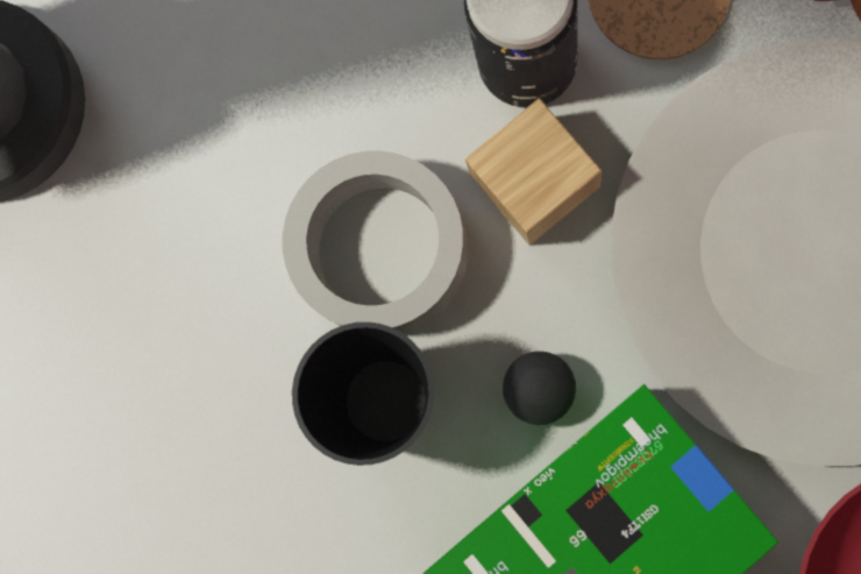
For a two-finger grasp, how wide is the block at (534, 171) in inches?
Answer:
Around 2.3 inches, I'd say.
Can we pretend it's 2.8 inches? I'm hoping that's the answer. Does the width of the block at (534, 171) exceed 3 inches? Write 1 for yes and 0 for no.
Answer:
0
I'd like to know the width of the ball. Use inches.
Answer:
roughly 1.6 inches
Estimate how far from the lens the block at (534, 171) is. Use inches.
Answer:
Roughly 35.8 inches.
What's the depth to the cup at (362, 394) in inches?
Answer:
I'd say 37 inches.
